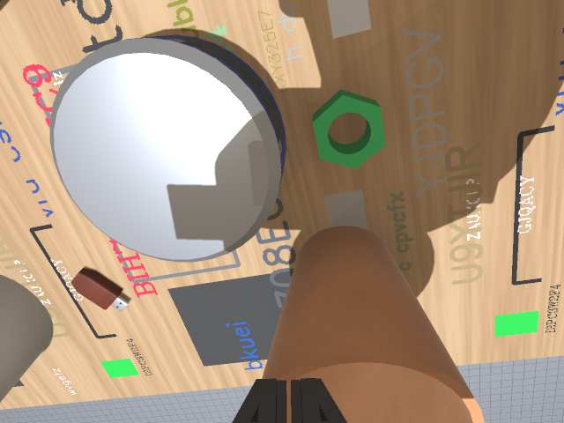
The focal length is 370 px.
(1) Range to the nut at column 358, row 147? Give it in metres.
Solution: 0.148
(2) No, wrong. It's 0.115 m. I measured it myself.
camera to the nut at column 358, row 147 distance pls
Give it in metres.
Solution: 0.115
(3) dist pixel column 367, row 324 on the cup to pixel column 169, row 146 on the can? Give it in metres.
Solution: 0.067
